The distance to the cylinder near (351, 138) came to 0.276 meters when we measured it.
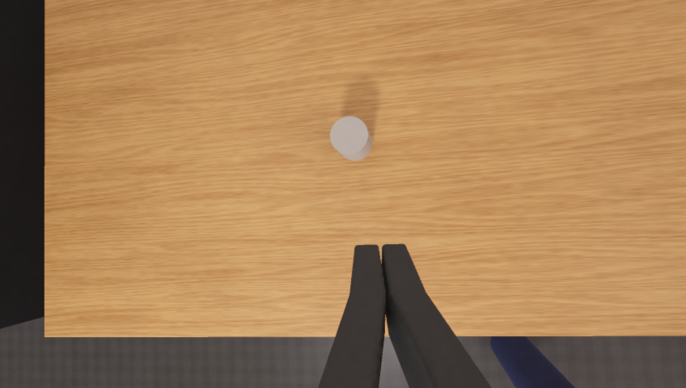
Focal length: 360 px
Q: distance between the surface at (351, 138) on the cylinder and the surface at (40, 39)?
0.518 meters

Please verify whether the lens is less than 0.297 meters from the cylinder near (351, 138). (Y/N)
Y

